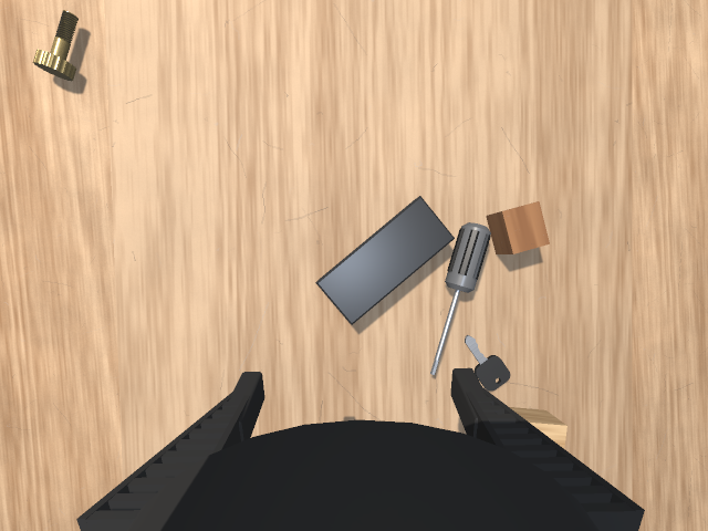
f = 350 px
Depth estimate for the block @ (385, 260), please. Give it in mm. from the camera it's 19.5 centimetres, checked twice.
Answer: 195 millimetres
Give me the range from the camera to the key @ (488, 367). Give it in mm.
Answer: 215 millimetres
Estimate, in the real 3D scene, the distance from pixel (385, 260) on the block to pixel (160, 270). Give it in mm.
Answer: 130 millimetres
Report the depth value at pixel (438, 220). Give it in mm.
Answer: 196 millimetres
